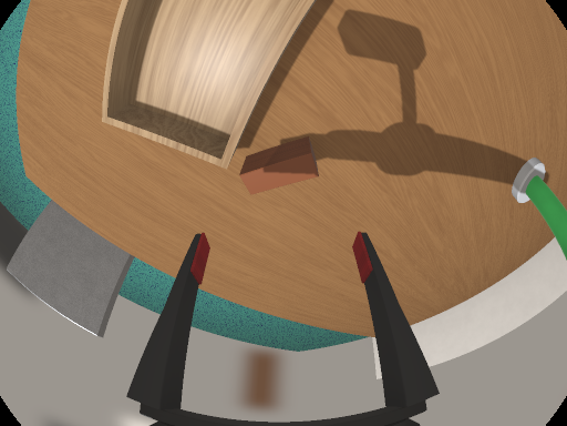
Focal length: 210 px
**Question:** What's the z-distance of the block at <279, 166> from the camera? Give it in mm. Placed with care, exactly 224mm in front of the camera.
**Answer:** 224mm.

